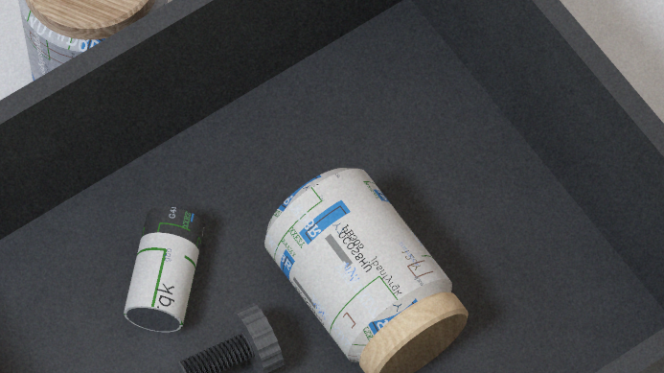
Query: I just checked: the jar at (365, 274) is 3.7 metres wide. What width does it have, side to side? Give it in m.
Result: 3.7 metres can't be right. It looks like about 0.067 metres.
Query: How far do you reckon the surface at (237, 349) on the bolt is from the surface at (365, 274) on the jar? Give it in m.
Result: 0.082 metres
